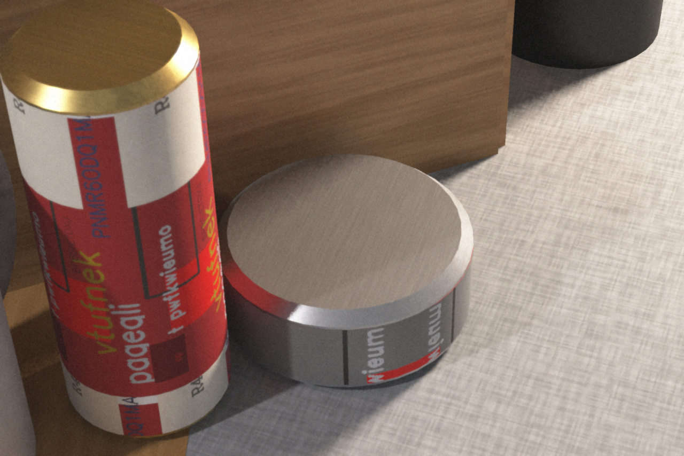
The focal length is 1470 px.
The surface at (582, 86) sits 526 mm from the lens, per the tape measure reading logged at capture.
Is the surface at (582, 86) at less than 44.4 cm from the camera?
No
